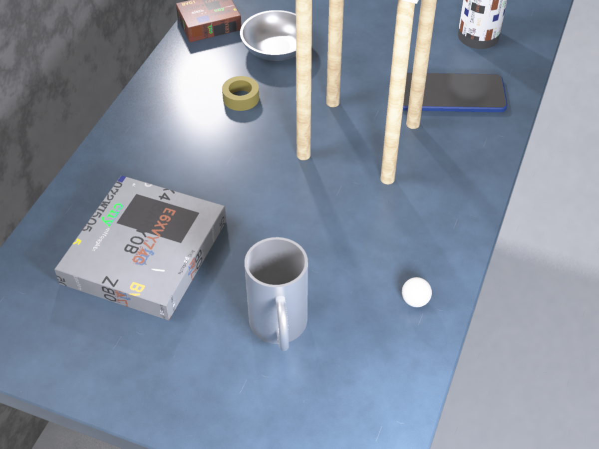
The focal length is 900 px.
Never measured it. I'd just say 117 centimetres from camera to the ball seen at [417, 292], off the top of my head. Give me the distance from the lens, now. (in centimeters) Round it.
about 99 centimetres
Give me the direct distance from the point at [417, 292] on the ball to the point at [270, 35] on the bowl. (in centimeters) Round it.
about 52 centimetres
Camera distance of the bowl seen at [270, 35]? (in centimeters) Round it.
about 133 centimetres
